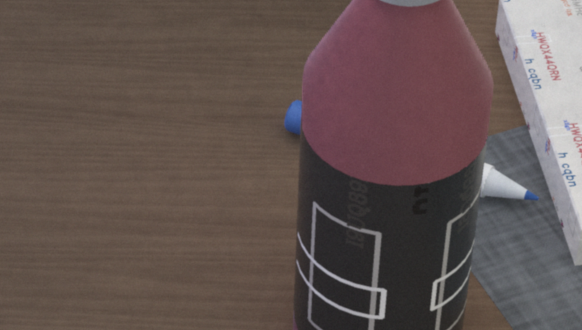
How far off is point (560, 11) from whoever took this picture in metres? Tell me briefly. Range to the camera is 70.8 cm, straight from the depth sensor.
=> The z-distance from the camera to point (560, 11) is 0.708 m.
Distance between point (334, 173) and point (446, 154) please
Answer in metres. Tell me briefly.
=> Between point (334, 173) and point (446, 154), the distance is 0.033 m.
